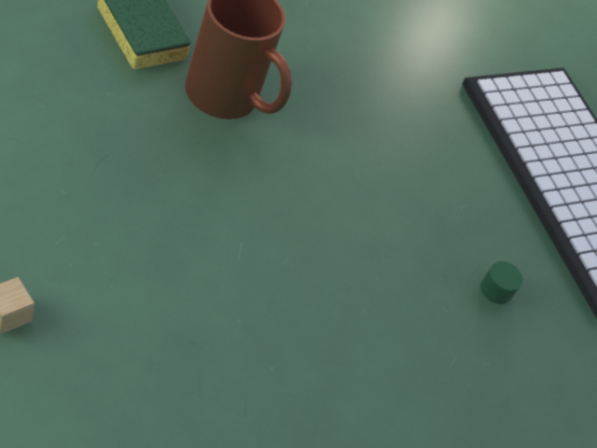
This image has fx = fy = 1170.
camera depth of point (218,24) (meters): 1.046
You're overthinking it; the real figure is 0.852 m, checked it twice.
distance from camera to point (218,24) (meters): 0.852
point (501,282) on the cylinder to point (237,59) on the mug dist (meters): 0.256
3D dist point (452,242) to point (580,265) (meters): 0.102
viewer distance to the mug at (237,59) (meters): 0.866
